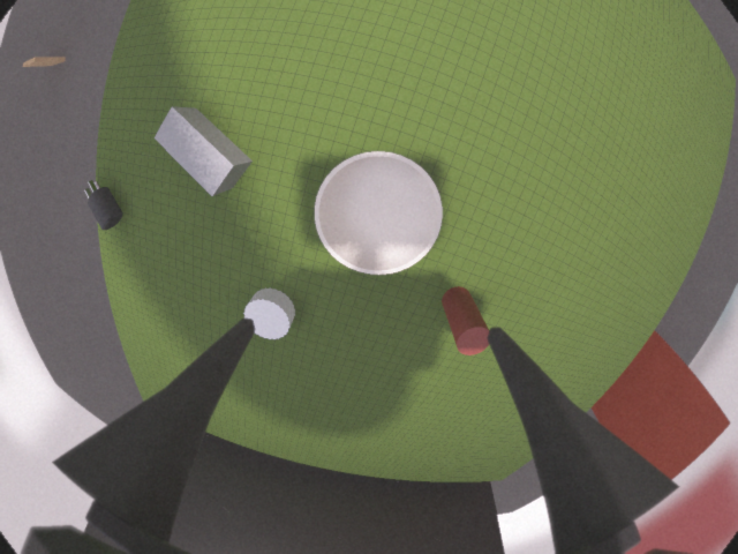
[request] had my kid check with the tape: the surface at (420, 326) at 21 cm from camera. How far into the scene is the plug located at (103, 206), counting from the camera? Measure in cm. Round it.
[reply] 15 cm
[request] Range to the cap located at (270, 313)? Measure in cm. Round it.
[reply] 19 cm
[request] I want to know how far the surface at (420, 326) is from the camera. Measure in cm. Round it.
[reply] 21 cm
